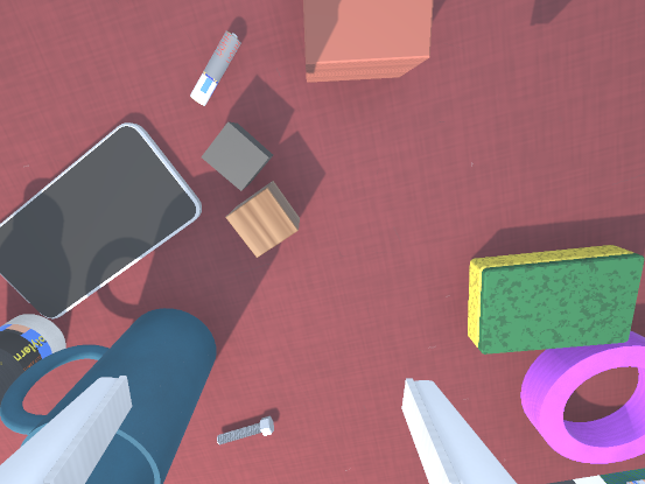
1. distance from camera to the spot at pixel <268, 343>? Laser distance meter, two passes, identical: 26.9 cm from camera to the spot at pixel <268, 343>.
The stated value is 26.9 cm.
